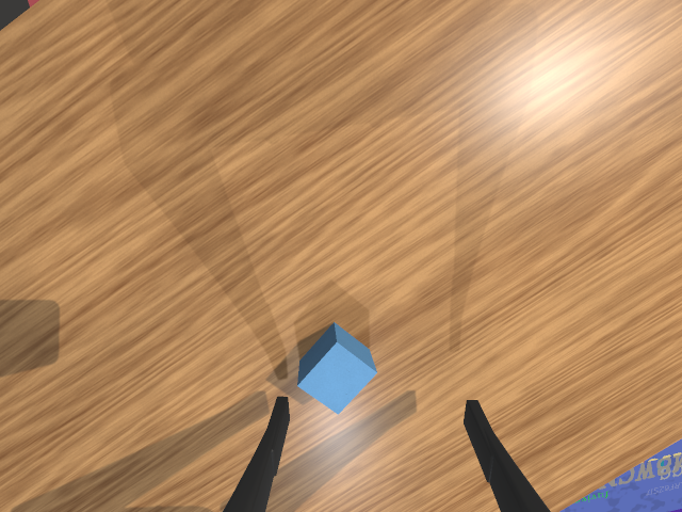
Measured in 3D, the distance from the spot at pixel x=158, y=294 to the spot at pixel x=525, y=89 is 204 millimeters.
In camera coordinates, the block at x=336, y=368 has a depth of 144 millimeters.
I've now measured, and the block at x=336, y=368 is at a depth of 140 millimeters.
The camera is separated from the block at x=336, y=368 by 140 millimeters.
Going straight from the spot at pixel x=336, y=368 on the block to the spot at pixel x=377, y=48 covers 142 millimeters.
